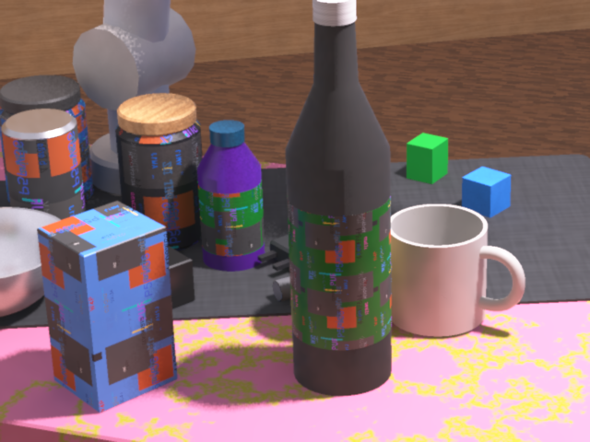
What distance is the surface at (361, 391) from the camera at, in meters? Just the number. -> 1.166
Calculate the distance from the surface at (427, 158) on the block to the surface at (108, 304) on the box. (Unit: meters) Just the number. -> 0.47
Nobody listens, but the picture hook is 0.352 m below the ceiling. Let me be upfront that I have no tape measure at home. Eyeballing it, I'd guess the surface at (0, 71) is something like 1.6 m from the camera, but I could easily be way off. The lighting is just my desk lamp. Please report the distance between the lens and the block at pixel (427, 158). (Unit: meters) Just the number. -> 1.496
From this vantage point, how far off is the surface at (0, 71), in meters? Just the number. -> 4.281
